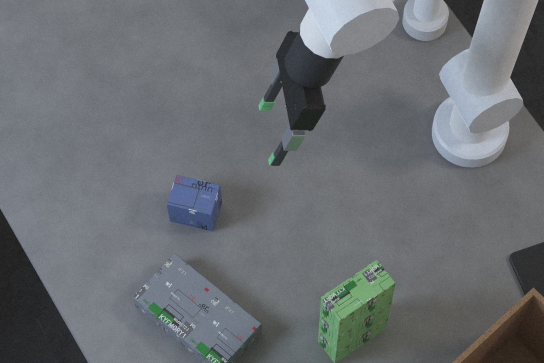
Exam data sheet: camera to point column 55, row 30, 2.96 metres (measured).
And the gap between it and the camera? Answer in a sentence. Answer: It's 2.96 metres away.
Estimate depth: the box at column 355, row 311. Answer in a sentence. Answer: The depth is 2.45 metres.
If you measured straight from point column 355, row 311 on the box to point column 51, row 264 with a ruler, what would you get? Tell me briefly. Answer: 0.64 metres
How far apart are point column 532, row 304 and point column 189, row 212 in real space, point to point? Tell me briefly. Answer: Straight line: 0.67 metres.
